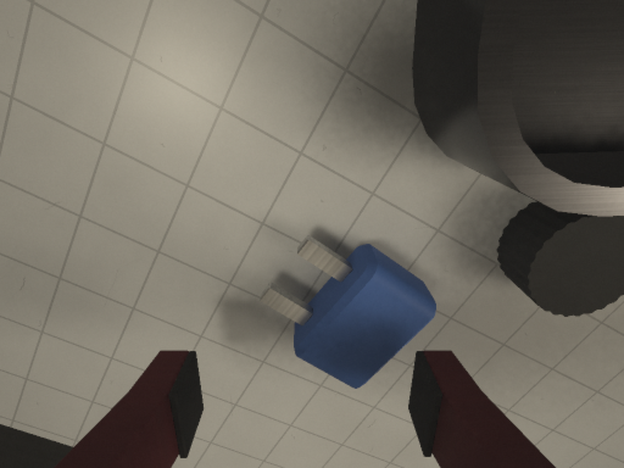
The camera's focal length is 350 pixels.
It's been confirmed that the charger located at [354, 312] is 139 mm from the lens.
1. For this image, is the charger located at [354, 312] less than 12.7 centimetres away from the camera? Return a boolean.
false
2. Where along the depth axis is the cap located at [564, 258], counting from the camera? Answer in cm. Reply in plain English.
Seen from the camera, the cap located at [564, 258] lies at a depth of 13.5 centimetres.
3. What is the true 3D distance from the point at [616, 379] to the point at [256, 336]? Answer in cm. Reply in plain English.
A straight line from the point at [616, 379] to the point at [256, 336] would be 20 centimetres long.
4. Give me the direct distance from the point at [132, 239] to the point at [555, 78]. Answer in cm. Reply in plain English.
Measured in 3D, the distance from the point at [132, 239] to the point at [555, 78] is 18.3 centimetres.
